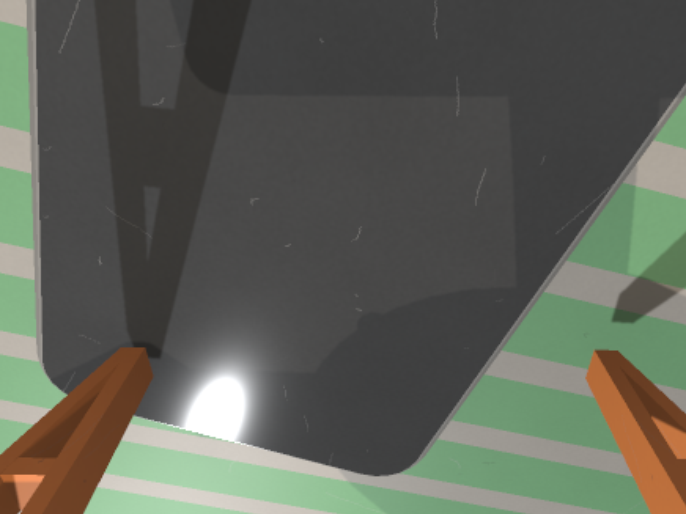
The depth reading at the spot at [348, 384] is 9 centimetres.
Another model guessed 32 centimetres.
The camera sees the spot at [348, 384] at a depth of 9 centimetres.
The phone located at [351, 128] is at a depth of 6 centimetres.
